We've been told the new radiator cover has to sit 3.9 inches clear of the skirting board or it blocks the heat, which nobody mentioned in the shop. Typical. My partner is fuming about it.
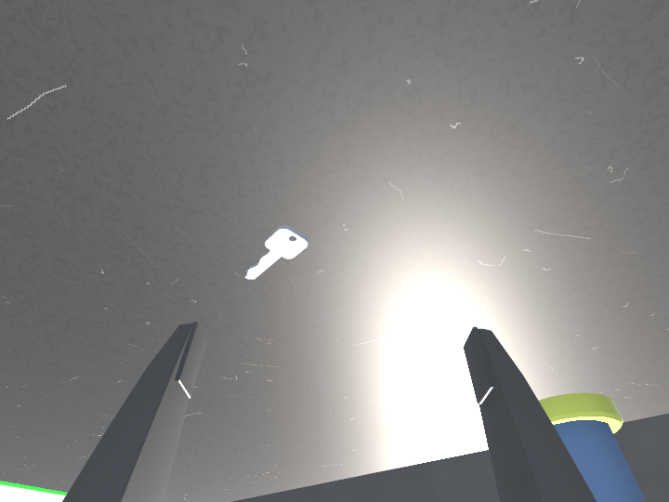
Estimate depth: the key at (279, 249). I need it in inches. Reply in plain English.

Roughly 8.1 inches from the viewpoint.

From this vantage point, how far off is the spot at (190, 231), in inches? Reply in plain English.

It's roughly 7.9 inches from the lens.

